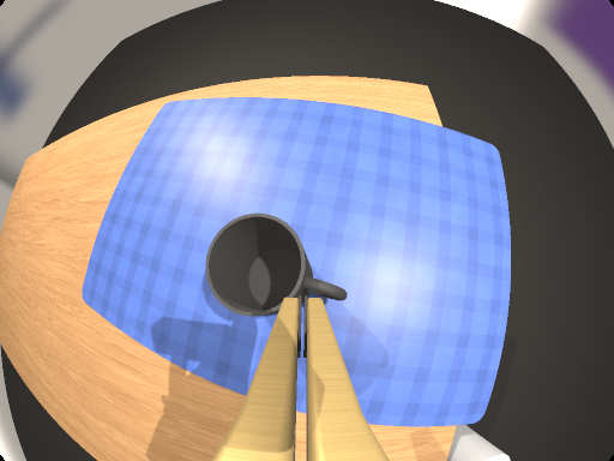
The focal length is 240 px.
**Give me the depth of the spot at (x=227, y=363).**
Roughly 24.2 centimeters from the viewpoint.

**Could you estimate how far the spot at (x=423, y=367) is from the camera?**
It's roughly 22.2 centimeters from the lens.

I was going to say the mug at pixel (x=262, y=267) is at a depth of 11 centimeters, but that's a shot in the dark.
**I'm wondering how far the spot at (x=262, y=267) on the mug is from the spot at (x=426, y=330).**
21 centimeters

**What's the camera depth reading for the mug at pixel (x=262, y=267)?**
Its depth is about 27.2 centimeters.

